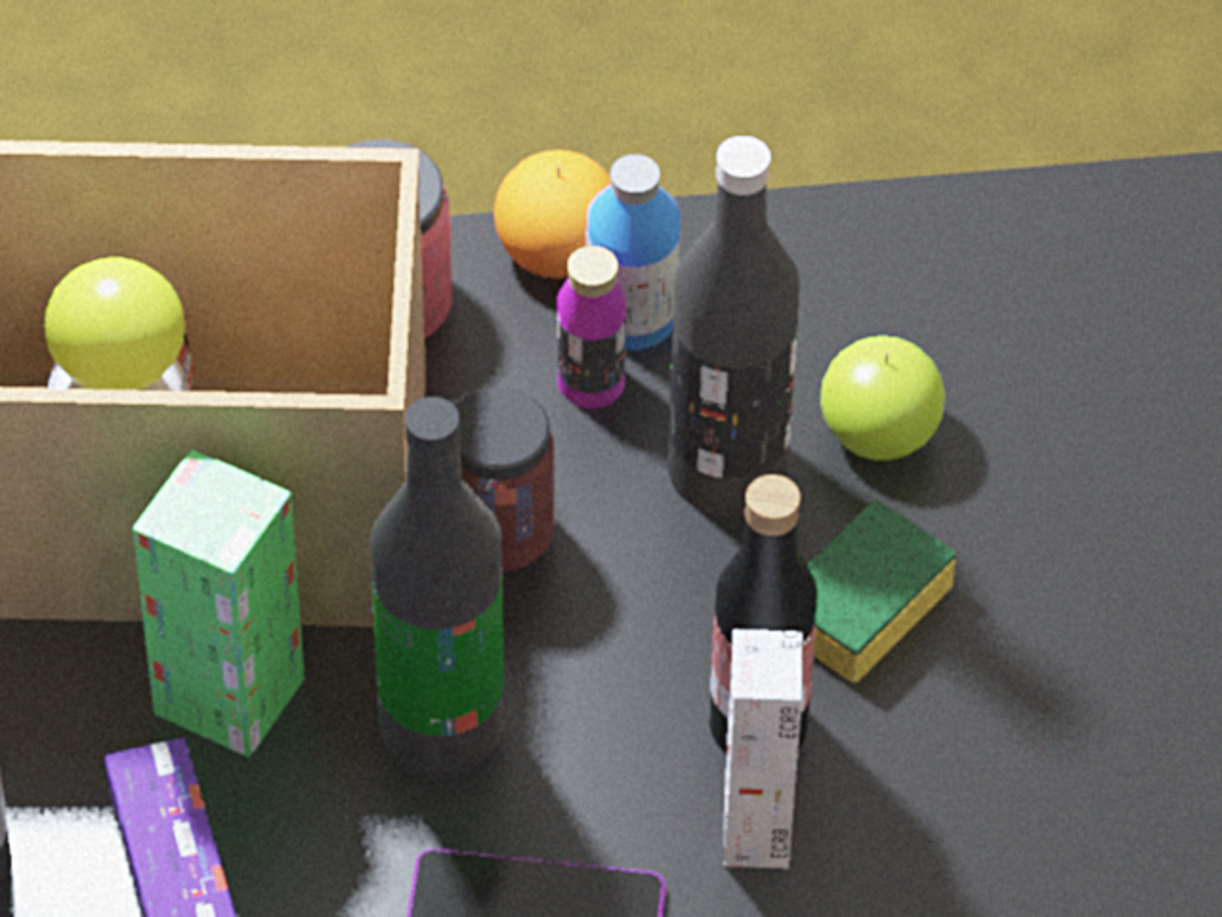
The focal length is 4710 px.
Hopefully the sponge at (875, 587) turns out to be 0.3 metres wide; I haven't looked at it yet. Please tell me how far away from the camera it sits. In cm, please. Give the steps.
Actual size ≈ 7.2 cm
Edges: (827, 545), (909, 628)
Apparent size = √((909 − 827)² + (628 − 545)²) = 117 px
Depth = focal length × actual size / apparent size = 4710 × 7.2 / 117 = 289.8 cm
